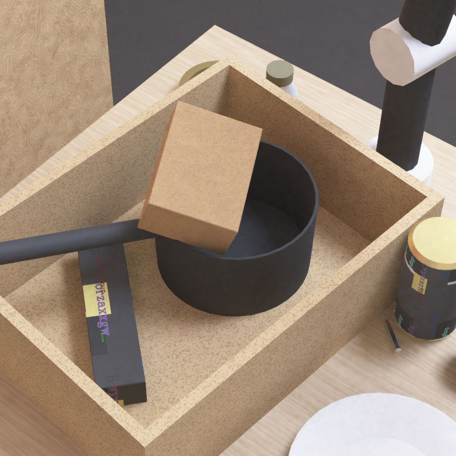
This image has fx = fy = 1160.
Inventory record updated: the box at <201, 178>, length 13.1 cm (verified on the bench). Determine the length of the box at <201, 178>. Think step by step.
True size ≈ 13.1 cm (your figure)
So the length is 13.1 cm.
